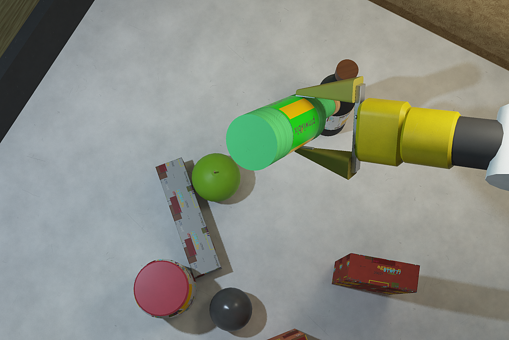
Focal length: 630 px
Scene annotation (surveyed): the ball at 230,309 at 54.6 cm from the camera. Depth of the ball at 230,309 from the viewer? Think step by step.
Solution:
Depth = 54.6 cm (from the question)
There's nothing to calculate: the depth is 54.6 cm.
